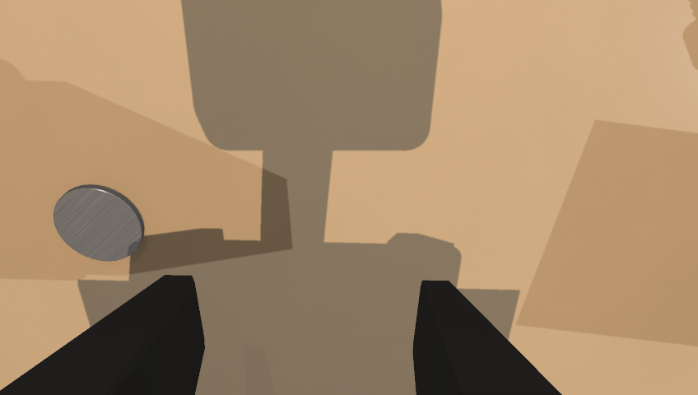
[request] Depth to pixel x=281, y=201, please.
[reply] About 0.115m
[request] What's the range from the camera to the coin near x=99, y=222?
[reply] About 0.116m
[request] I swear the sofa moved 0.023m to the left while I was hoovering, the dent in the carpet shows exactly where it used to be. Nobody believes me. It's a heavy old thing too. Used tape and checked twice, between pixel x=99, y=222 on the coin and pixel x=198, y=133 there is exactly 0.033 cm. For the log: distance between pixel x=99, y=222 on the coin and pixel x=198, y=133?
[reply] 0.033 cm can't be right. It looks like about 0.033m.
